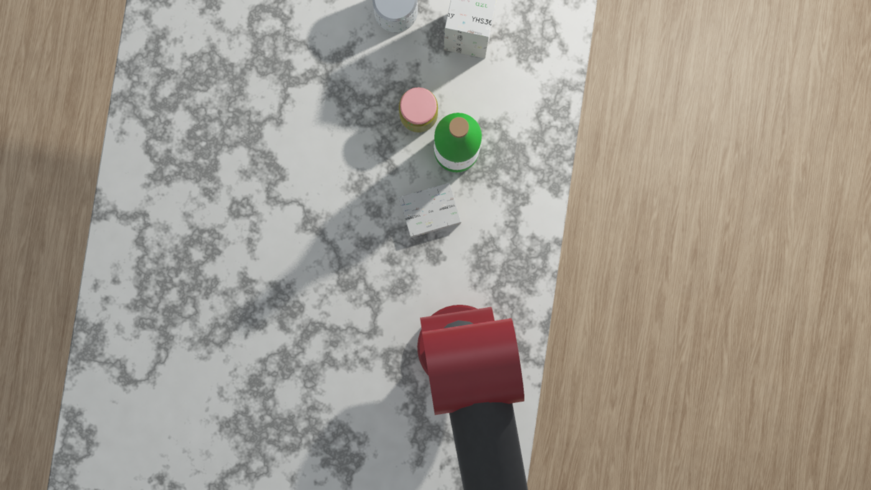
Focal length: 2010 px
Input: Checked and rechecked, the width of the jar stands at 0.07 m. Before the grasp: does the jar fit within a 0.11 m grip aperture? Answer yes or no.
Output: yes
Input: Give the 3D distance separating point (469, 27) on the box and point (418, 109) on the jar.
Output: 0.2 m
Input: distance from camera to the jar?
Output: It's 3.65 m away.
